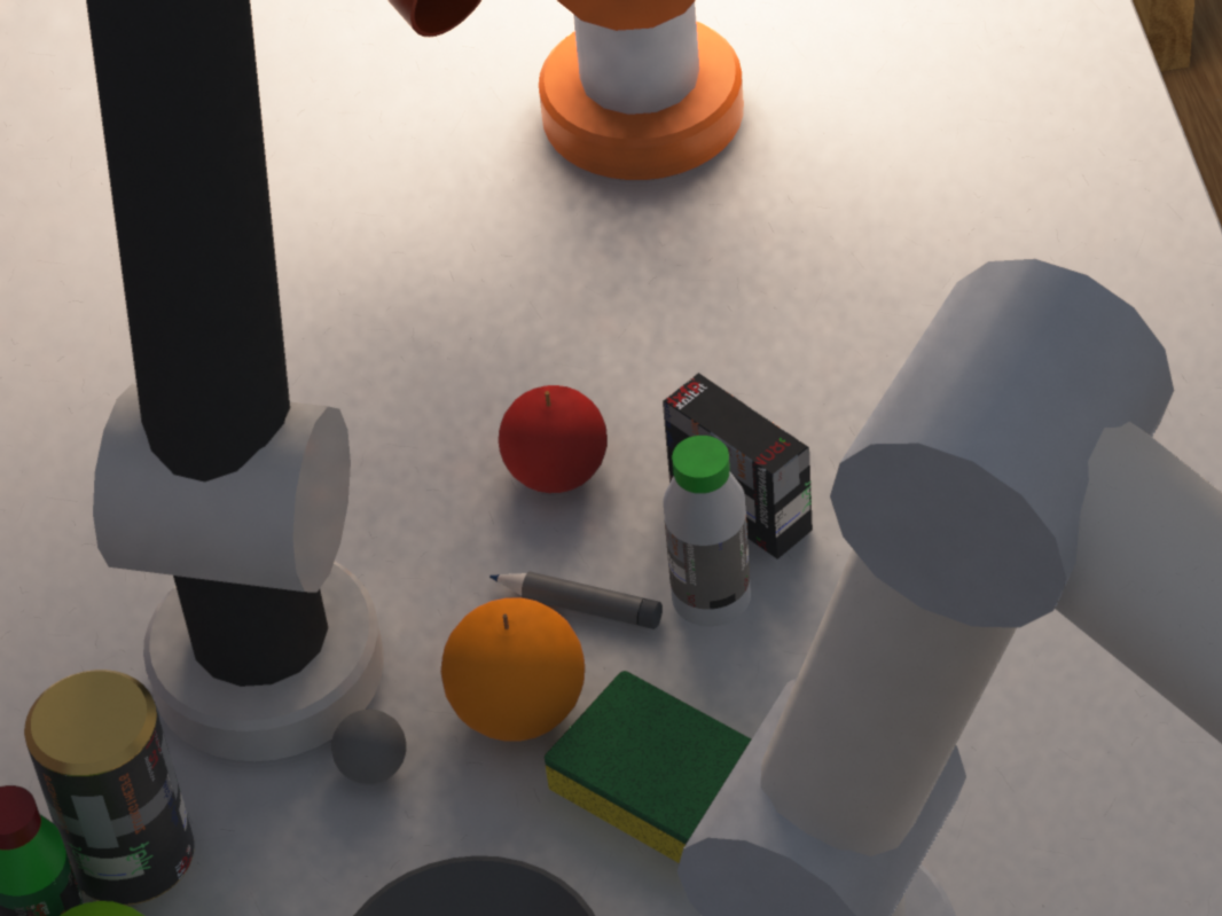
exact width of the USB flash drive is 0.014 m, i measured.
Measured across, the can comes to 0.06 m.
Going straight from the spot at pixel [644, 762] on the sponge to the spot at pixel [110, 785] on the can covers 0.28 m.
